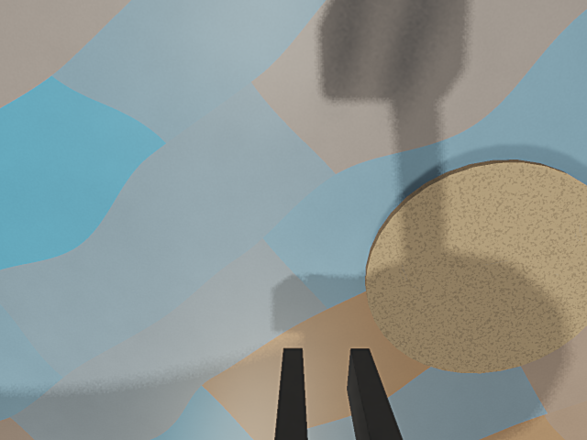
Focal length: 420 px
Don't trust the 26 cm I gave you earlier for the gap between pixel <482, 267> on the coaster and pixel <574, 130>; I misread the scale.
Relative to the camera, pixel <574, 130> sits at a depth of 14.9 cm.
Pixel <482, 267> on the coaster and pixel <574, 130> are 5.9 cm apart.
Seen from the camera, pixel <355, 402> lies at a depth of 11.5 cm.
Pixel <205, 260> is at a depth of 17.7 cm.
